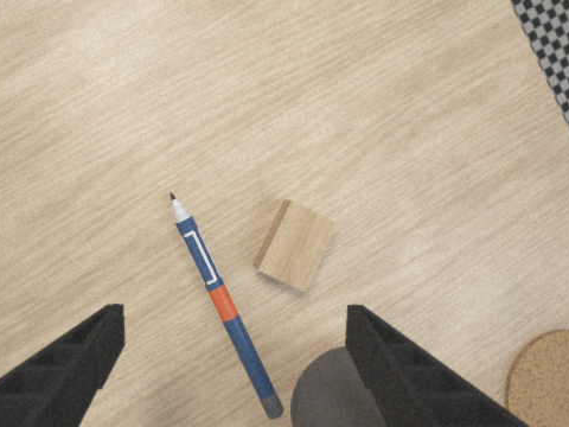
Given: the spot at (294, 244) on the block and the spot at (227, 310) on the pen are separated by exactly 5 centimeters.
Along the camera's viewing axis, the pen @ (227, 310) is 24 centimeters out.
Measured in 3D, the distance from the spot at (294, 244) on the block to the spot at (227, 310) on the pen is 5 centimeters.
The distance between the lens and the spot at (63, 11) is 22 centimeters.
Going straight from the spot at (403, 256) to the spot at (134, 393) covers 17 centimeters.
